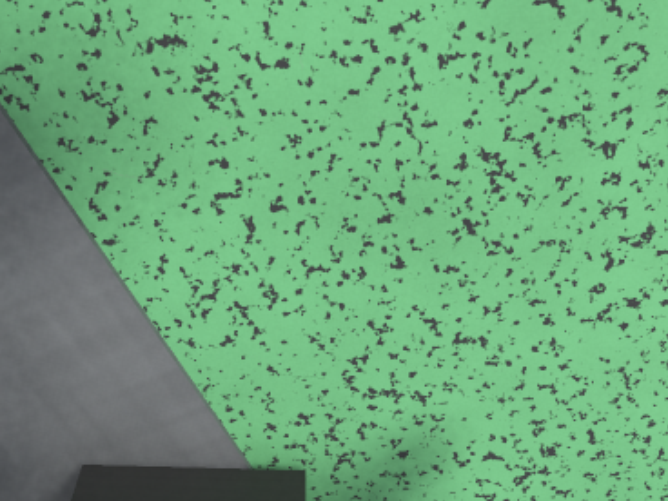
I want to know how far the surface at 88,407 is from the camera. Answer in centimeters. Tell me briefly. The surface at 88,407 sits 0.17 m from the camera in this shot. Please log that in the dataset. The camera is 17 cm from the surface at 88,407.
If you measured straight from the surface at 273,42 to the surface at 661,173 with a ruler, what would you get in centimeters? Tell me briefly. I get 7.7 cm.
